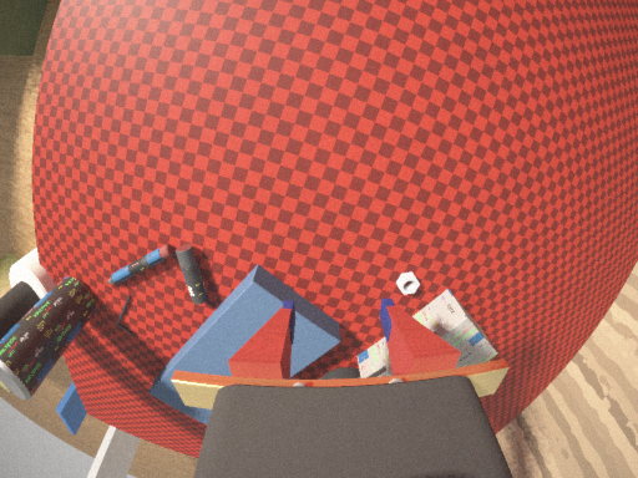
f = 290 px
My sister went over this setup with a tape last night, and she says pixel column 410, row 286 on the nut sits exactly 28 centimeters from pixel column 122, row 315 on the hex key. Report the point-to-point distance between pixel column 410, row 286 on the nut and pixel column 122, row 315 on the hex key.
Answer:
Using the given value, 28 centimeters.
